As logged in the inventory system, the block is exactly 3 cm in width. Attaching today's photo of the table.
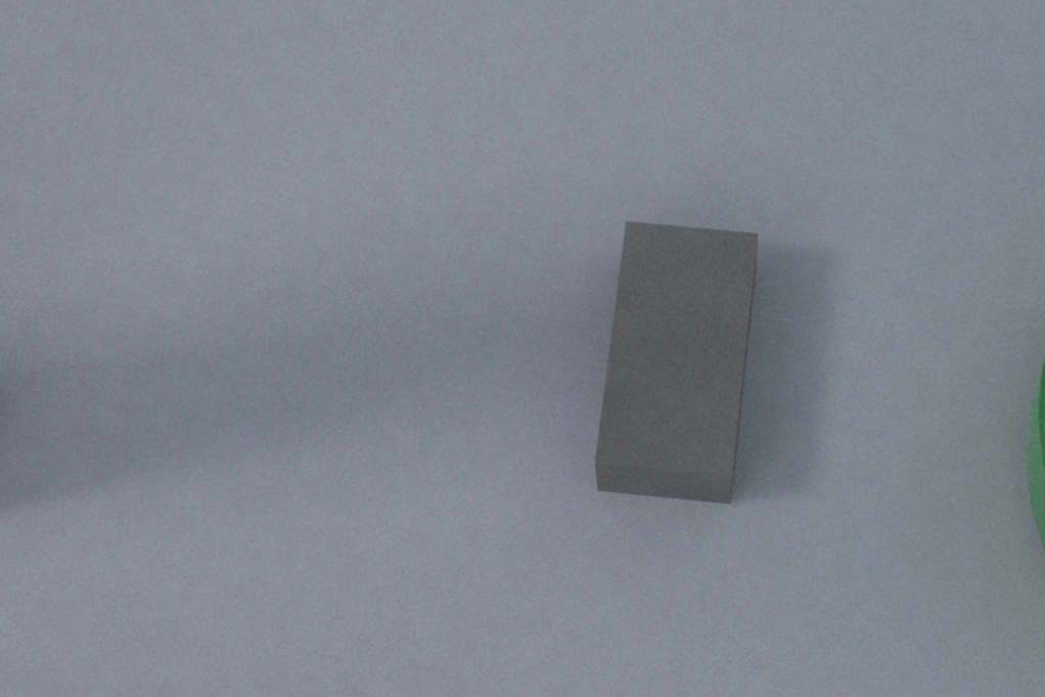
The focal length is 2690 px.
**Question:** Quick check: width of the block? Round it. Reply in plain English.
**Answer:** It's 3 cm, as stated.

